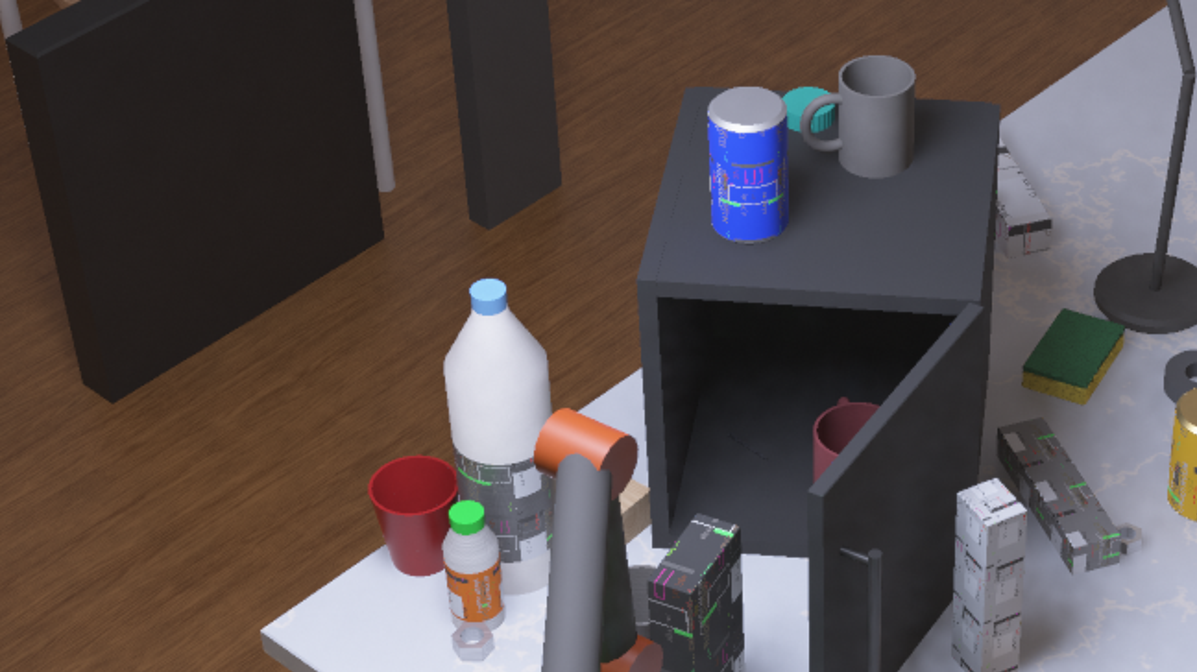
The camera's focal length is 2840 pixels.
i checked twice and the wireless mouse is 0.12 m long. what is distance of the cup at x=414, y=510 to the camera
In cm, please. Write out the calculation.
Physical span ≈ 10.6 cm
Endpoints: (412, 456), (412, 575)
Apparent span = 575 - 456 = 119 px
Distance = focal length · physical span / apparent span = 2840 · 10.6 / 119 = 253.0 cm
